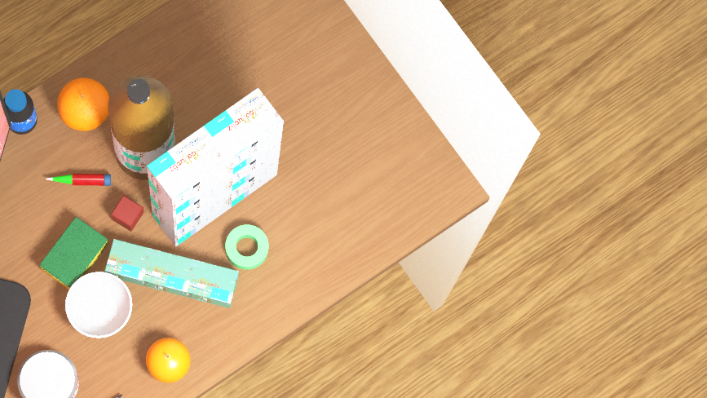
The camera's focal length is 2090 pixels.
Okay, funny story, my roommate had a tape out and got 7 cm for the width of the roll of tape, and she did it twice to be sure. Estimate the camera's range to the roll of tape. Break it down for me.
Real size = 7.0 cm (from the question)
Edge pixels: (226, 243), (268, 251)
Size in pixels = √((268 - 226)² + (251 - 243)²) = 43 px
Depth = focal length · real size / size in pixels = 2090 · 7.0 / 43 = 340.2 cm
